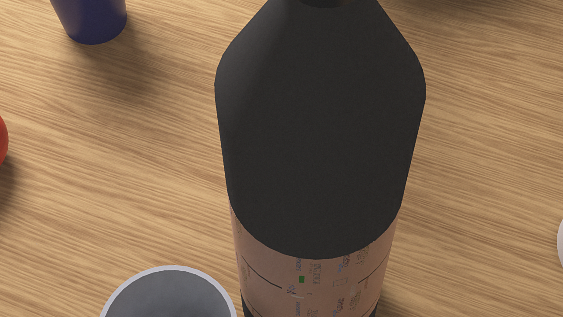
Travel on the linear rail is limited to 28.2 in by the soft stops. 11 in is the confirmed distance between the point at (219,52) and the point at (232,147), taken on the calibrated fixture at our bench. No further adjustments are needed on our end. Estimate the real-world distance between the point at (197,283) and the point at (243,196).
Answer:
4.4 in
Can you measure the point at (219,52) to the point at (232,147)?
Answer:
11 in
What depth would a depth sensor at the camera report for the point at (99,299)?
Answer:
18.5 in
